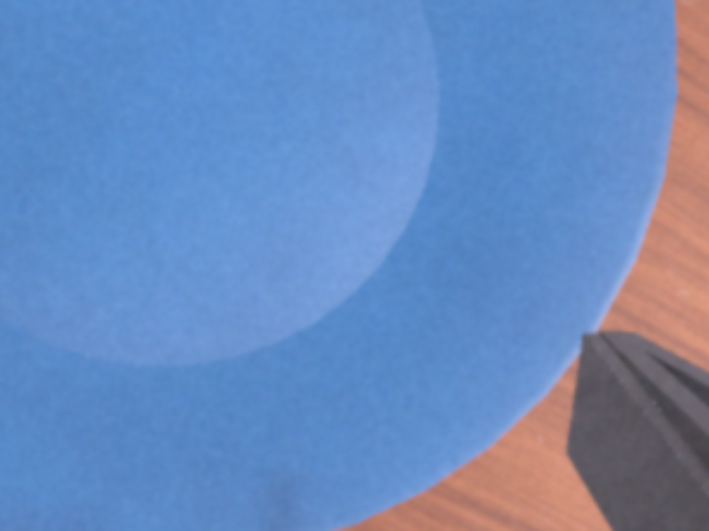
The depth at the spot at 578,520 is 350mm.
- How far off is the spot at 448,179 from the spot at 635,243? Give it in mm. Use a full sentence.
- The 3D distance between the spot at 635,243 and the spot at 448,179 comes to 55mm.
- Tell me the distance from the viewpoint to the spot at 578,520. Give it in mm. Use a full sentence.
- The camera is separated from the spot at 578,520 by 350mm.
